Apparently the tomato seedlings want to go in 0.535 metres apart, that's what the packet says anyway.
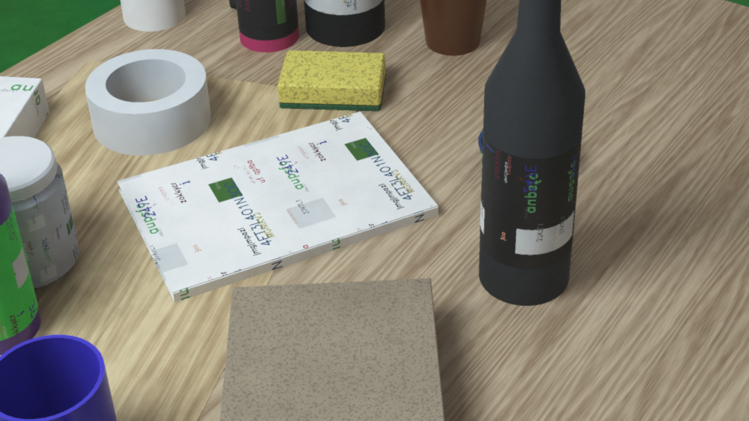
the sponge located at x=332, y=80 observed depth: 1.212 metres
